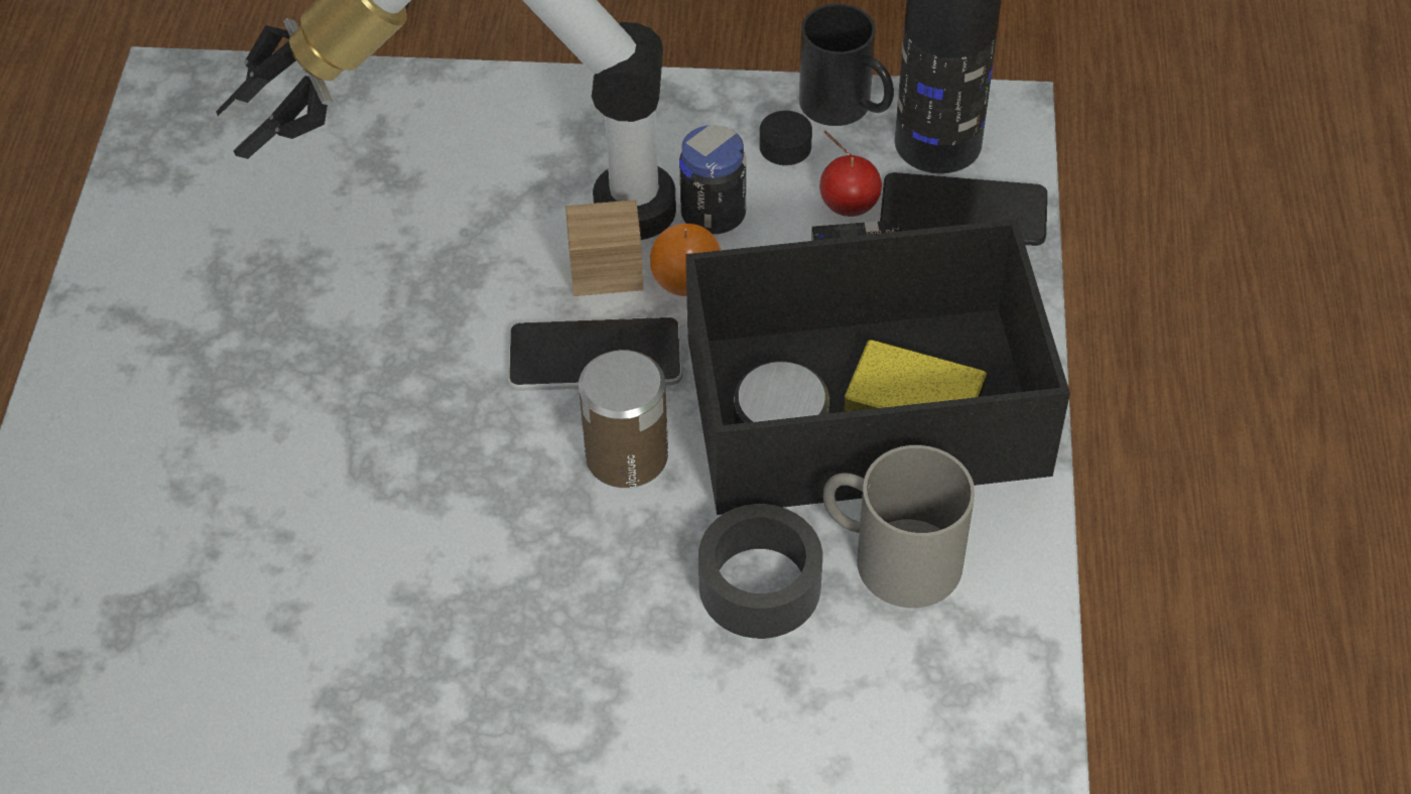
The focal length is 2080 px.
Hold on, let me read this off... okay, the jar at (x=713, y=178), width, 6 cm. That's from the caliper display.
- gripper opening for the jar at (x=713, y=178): 6 cm.
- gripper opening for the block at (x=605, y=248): 6 cm.
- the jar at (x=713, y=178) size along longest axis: 10 cm.
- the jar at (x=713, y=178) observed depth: 189 cm.
